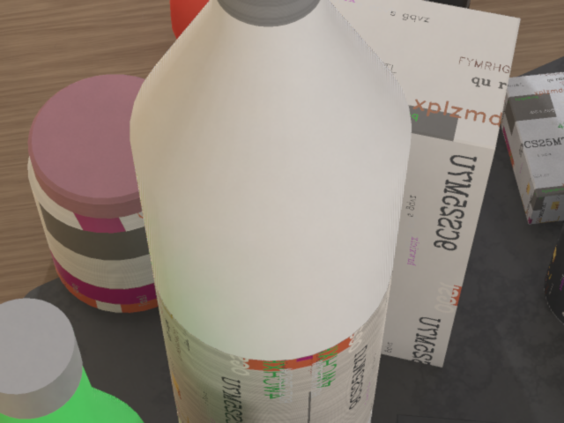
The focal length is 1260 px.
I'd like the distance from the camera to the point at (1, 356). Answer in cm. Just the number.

35.2

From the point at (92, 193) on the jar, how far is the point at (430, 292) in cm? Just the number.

15.2

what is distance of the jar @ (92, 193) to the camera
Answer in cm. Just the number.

54

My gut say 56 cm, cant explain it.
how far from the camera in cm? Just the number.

54

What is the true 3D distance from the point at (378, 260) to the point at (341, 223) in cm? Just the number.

4.5

